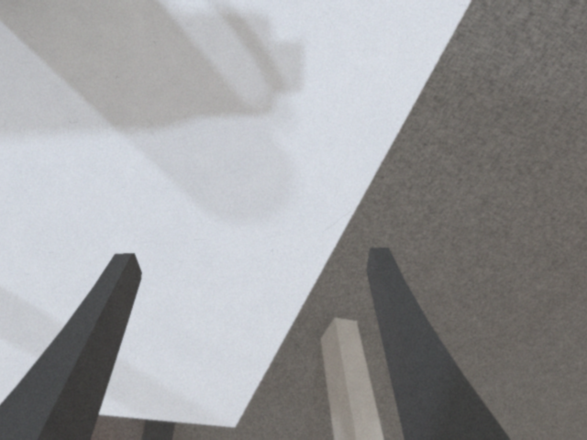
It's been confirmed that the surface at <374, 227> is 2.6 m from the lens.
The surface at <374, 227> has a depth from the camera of 2.6 m.
